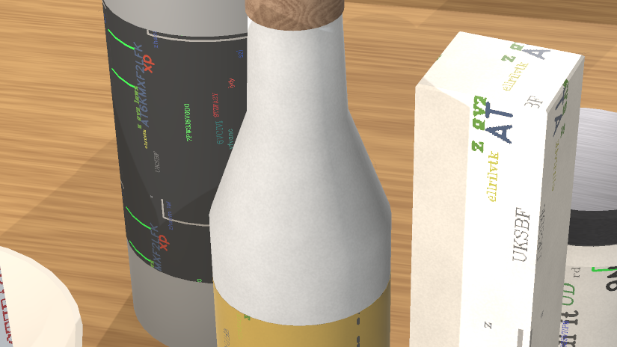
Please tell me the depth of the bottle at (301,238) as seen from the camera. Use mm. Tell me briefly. Depth: 496mm.
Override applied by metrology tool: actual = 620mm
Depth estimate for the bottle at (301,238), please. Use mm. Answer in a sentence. The depth is 620mm.
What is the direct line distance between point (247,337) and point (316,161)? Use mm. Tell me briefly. 86mm
